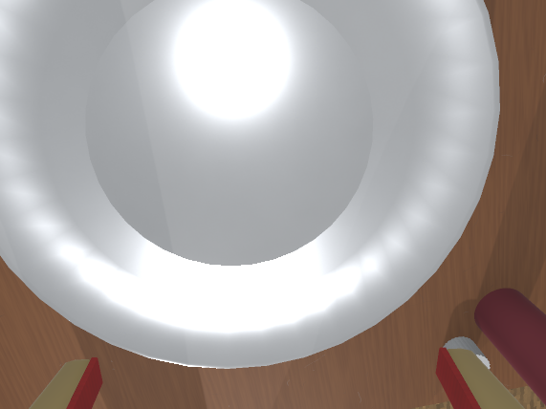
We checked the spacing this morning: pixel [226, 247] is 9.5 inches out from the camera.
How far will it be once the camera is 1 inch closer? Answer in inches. 8.5 inches
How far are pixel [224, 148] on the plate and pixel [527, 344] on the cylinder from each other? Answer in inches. 7.2 inches
